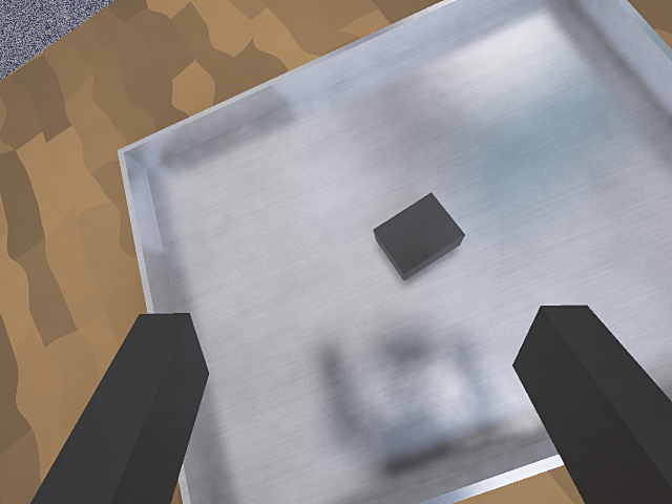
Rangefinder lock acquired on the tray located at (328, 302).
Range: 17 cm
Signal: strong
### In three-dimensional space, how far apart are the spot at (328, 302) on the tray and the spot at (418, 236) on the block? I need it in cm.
Approx. 5 cm.

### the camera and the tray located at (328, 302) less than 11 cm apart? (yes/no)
No.

